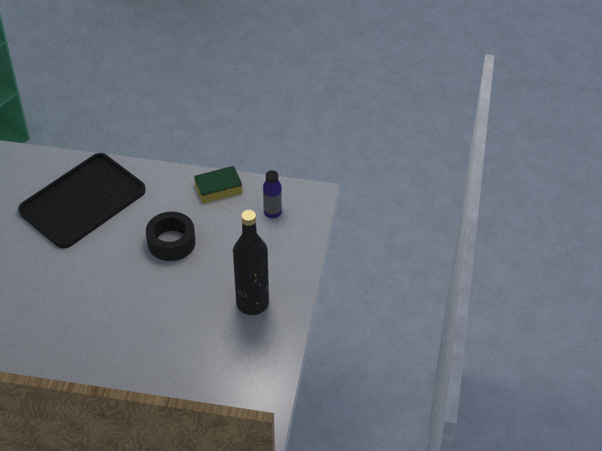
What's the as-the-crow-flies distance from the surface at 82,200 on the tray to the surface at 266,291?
0.57 m.
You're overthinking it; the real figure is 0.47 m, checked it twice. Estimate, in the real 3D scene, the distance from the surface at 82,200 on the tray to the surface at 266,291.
0.47 m.
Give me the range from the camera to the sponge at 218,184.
2.41 m.
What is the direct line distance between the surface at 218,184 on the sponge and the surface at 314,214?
0.2 m.
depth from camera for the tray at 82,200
2.42 m.
